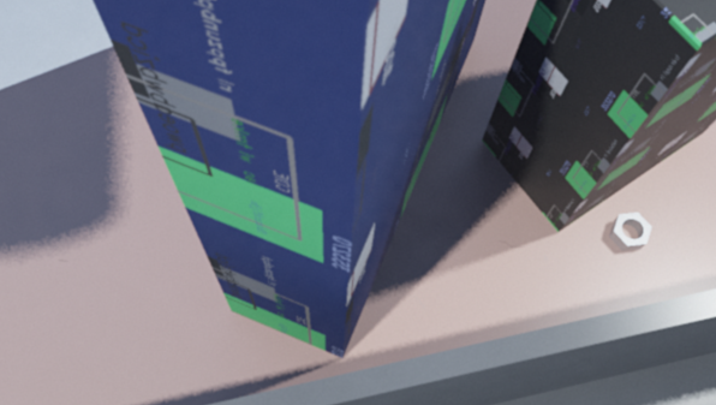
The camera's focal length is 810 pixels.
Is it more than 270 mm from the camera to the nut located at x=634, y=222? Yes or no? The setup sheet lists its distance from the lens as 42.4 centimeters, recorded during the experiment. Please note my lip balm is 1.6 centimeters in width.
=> yes
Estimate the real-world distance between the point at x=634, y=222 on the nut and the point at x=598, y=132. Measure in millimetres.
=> It comes to 102 mm.
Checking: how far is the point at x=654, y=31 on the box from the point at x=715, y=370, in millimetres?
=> It comes to 198 mm.
